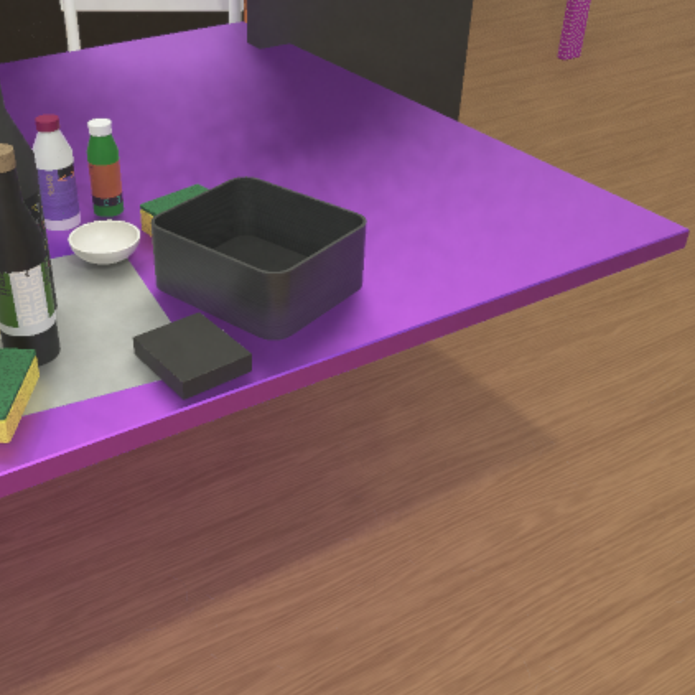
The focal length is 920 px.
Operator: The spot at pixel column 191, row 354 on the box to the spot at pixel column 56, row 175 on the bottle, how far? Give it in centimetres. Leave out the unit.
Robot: 38.3
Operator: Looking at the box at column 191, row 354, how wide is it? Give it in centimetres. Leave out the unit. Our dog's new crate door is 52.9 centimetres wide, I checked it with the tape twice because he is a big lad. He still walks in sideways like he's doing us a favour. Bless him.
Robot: 8.9
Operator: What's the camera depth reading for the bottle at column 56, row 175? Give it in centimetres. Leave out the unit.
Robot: 119.2
